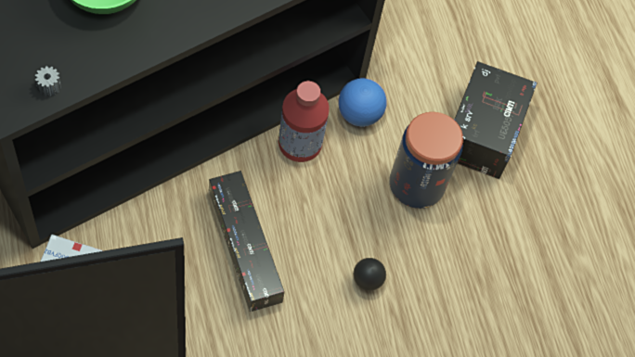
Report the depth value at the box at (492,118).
~1.62 metres
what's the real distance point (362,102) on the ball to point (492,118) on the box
~0.17 metres
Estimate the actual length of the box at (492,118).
~0.14 metres
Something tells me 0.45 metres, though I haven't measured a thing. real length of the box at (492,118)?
~0.14 metres
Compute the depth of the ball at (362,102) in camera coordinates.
~1.64 metres
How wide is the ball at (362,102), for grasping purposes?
~0.06 metres
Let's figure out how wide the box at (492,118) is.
~0.08 metres
